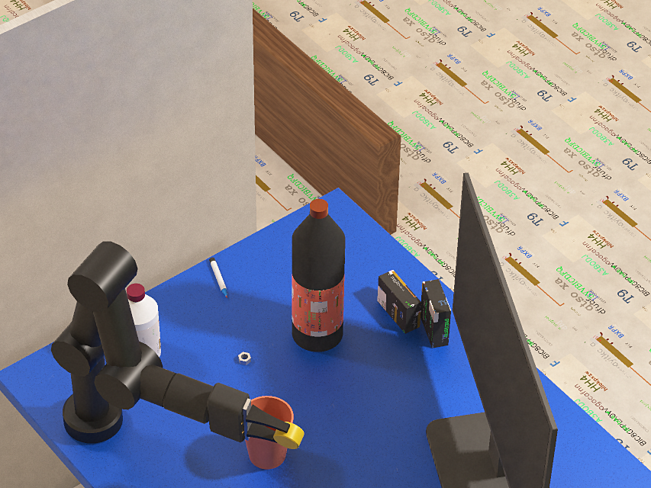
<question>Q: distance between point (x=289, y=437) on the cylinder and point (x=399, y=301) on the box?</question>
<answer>~1.6 ft</answer>
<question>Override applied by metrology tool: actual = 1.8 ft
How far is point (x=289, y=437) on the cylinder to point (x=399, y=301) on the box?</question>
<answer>1.8 ft</answer>
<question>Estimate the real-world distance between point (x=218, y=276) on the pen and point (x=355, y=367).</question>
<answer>~1.2 ft</answer>
